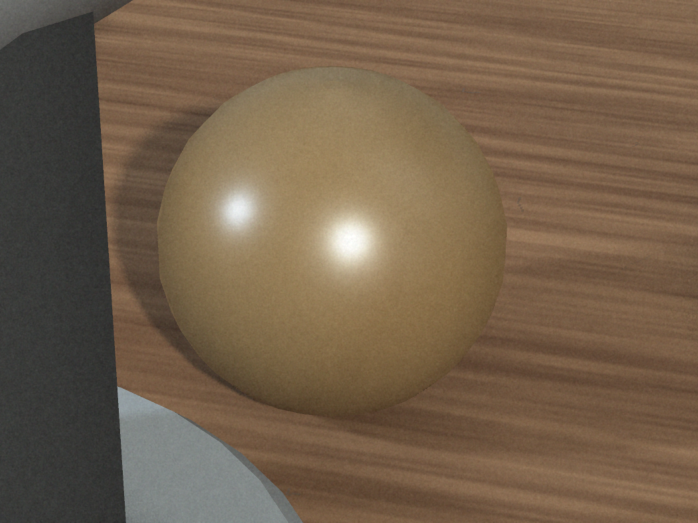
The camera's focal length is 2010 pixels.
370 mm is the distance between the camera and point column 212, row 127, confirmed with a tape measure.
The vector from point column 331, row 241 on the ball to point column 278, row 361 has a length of 26 mm.
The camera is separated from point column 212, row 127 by 370 mm.
